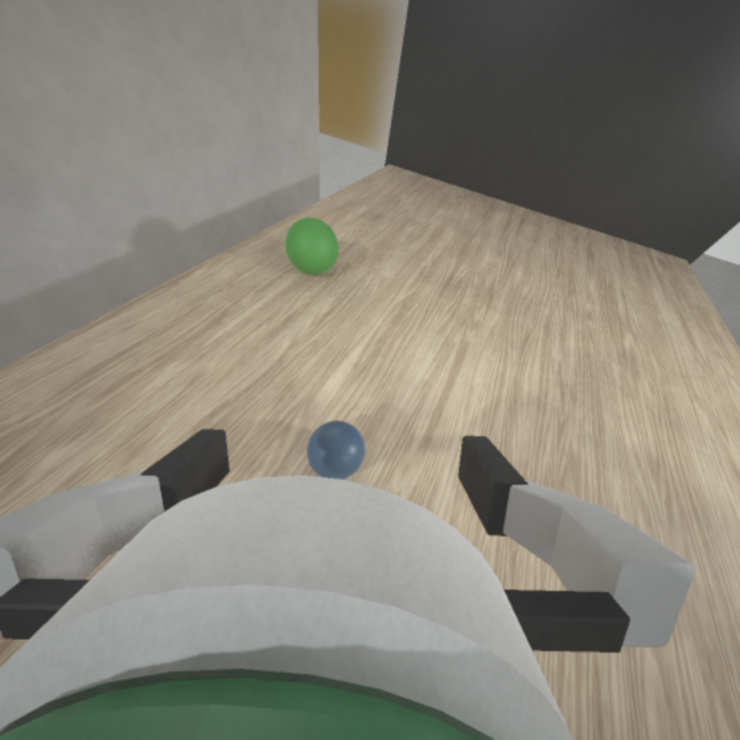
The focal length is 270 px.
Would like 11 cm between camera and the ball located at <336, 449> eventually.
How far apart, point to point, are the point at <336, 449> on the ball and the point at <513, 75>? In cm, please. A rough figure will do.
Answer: 76 cm
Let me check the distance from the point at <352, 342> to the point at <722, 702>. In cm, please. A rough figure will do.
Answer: 35 cm
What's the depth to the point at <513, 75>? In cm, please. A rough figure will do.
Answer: 51 cm
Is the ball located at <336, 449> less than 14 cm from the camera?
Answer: nope
